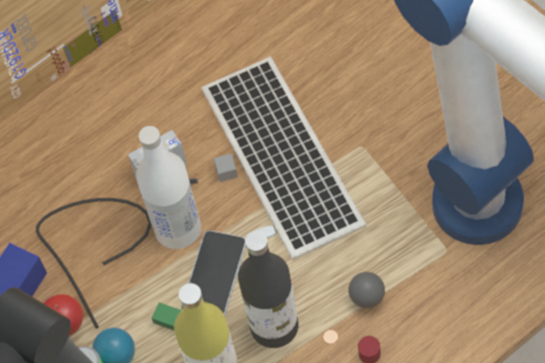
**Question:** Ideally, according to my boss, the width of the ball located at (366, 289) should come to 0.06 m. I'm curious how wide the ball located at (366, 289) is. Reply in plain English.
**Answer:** Width-wise, the ball located at (366, 289) comes in at 0.05 m.

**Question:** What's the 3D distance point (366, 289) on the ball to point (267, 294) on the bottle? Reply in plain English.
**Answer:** In the real scene, point (366, 289) on the ball and point (267, 294) on the bottle are separated by 0.21 m, point to point.

